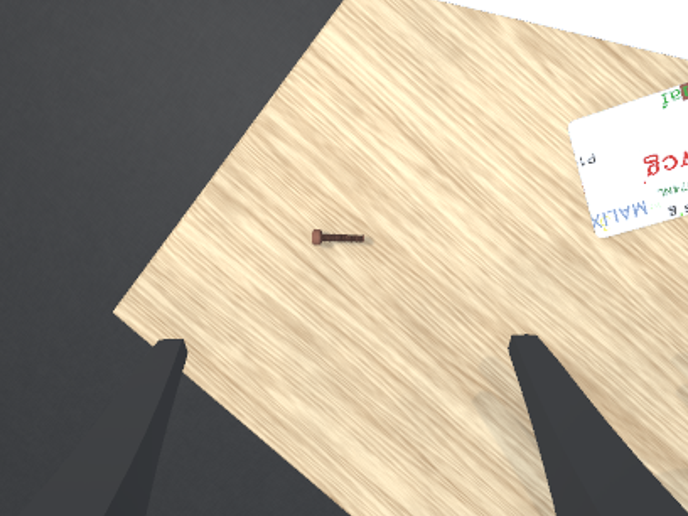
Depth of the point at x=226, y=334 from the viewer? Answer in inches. 10.1 inches
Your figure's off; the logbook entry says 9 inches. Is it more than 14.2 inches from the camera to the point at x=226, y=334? no
